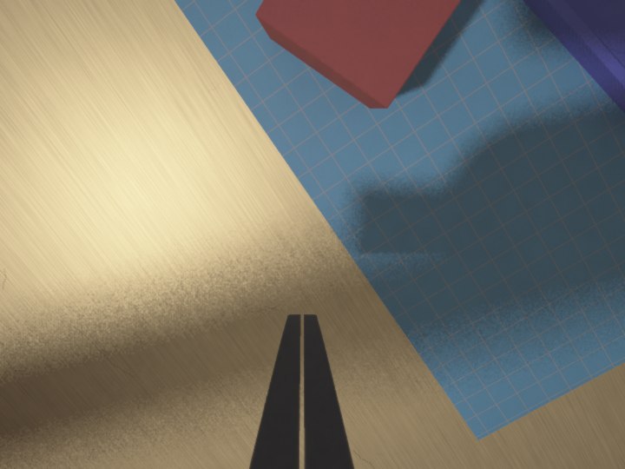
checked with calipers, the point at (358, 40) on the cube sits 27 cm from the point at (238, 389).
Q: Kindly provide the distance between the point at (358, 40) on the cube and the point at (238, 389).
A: Based on your figure, 27 cm.
